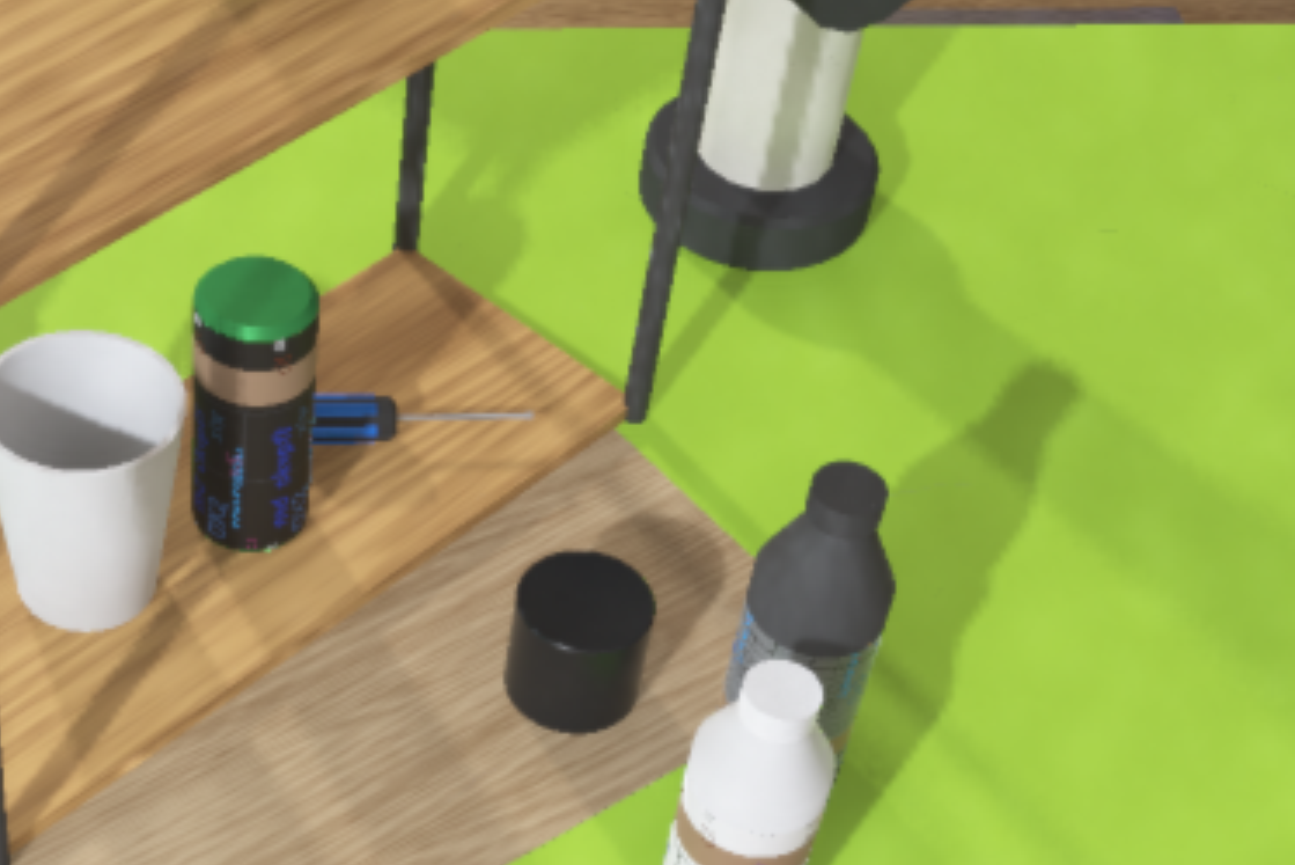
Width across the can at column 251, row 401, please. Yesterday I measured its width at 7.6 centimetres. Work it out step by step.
Actual span = 7.6 cm (as stated)
So the width is 7.6 cm.
